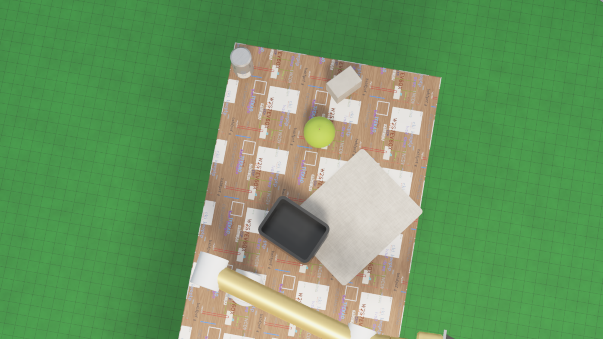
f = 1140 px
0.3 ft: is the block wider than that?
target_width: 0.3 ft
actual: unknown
No.
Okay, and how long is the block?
Approximately 0.3 ft.
